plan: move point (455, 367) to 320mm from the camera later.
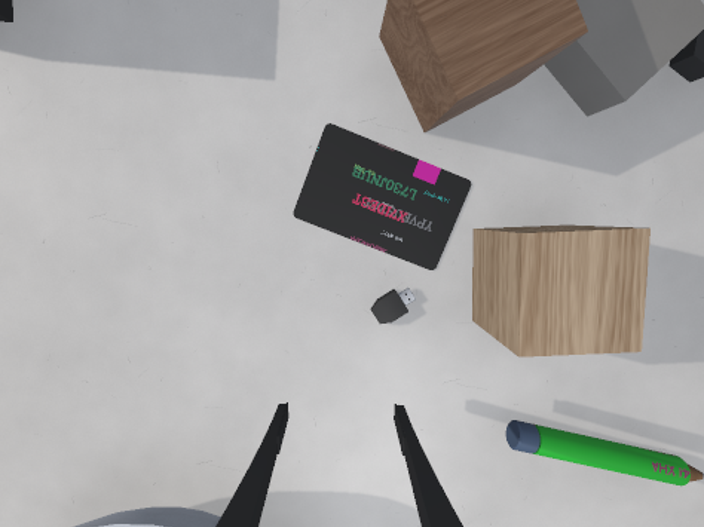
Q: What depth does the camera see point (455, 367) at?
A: 210mm
